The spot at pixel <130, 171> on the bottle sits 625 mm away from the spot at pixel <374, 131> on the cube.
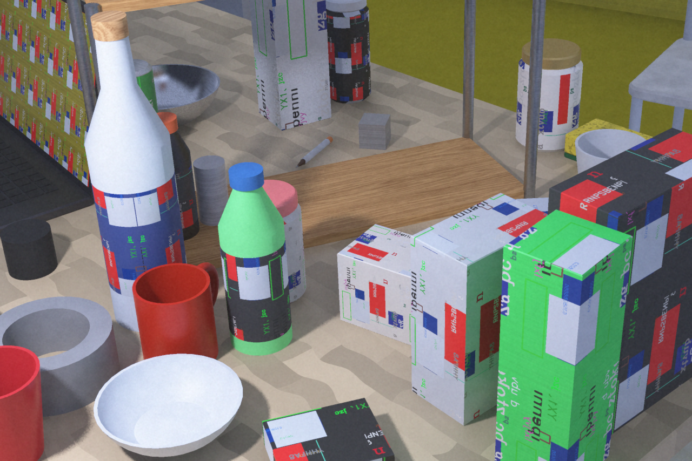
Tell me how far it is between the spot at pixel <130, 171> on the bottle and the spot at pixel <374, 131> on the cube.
625 mm
